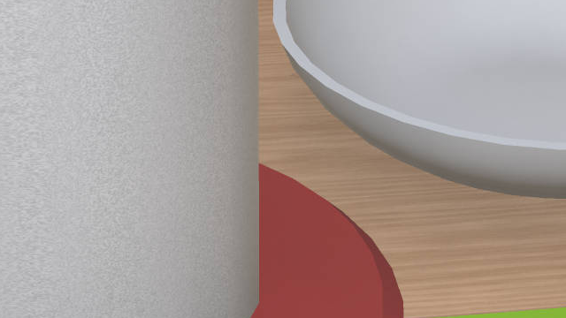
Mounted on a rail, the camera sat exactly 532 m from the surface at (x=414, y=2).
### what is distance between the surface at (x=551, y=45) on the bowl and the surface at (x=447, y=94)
38 mm

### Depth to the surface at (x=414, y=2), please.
I think there's been a mix-up: it looks like 532 mm, not 532 m.

